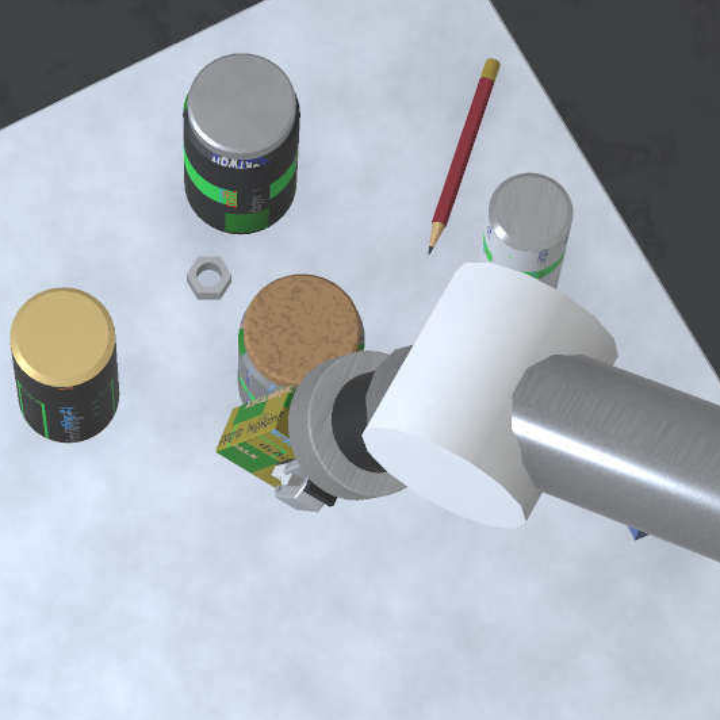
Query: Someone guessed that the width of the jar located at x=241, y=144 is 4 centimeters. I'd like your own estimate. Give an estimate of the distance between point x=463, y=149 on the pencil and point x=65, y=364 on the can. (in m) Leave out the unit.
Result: 0.34
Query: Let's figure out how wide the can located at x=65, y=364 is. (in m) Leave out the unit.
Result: 0.07
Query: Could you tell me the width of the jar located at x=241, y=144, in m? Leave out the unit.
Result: 0.07
